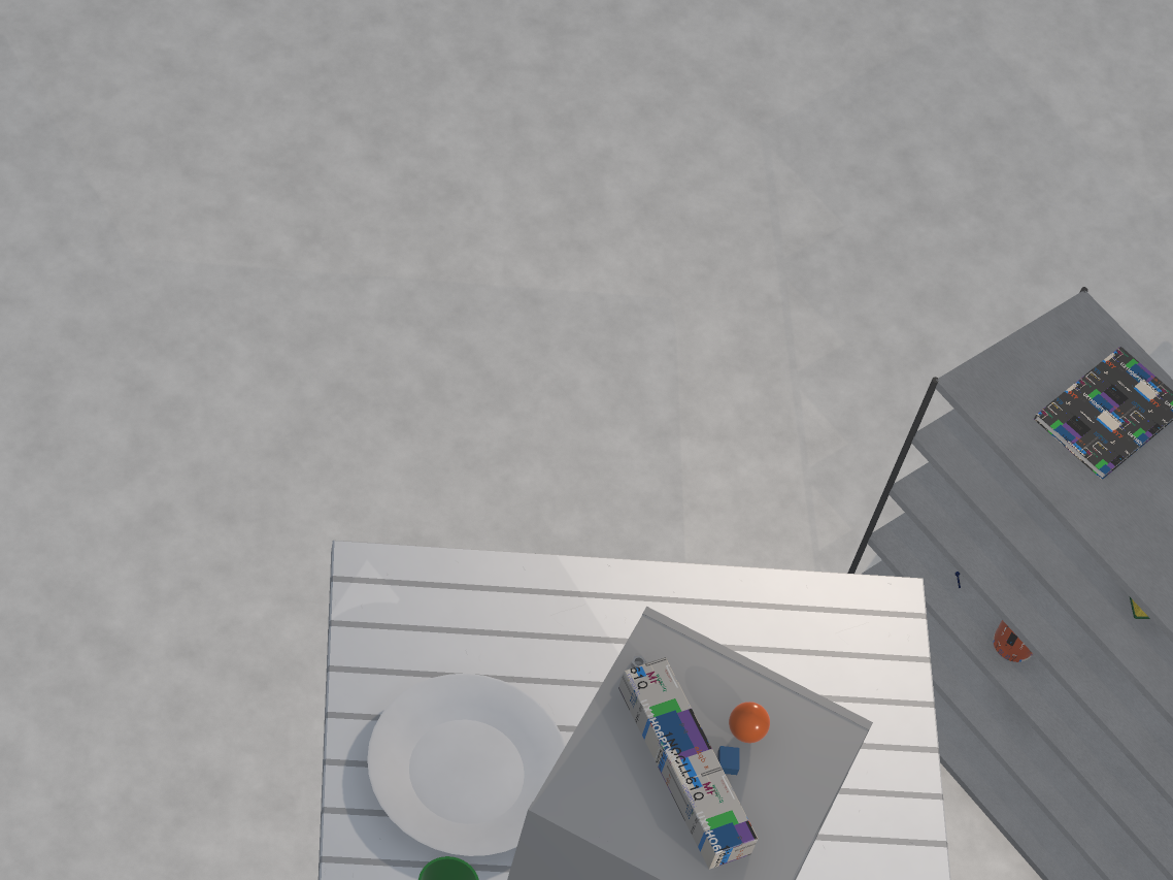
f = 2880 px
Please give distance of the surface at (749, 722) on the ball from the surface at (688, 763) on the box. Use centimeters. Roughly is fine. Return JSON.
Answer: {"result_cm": 8}
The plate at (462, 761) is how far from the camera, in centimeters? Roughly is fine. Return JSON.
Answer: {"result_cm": 324}
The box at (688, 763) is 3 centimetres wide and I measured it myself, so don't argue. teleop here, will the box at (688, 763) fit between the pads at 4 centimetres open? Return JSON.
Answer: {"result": true}
